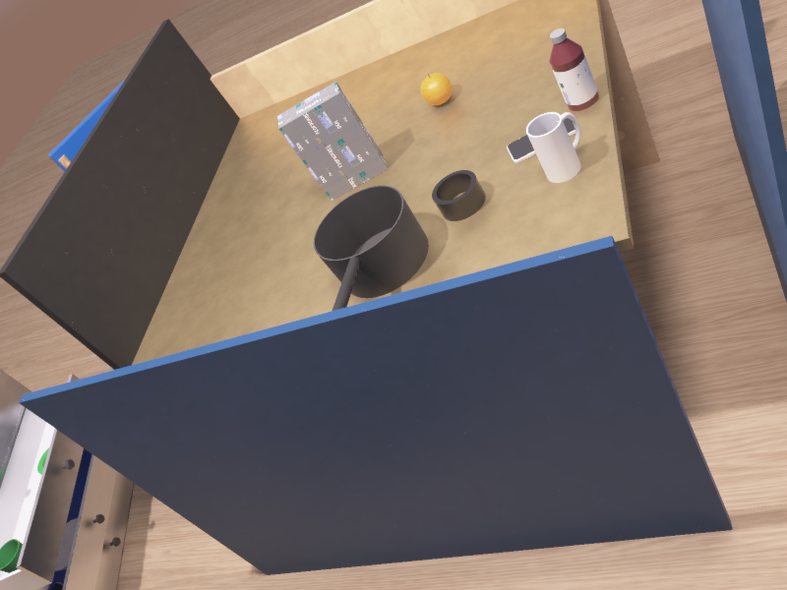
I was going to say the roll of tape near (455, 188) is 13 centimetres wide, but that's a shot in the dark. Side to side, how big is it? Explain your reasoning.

Distance ≈ 145.1 cm
Endpoints: (438, 208), (479, 183)
Span in pixels = √((479 - 438)² + (208 - 183)²) = 48 px
Focal length ≈ 740 px
True span = distance × span in pixels / focal length = 145.1 × 48 / 740 = 9.4 cm
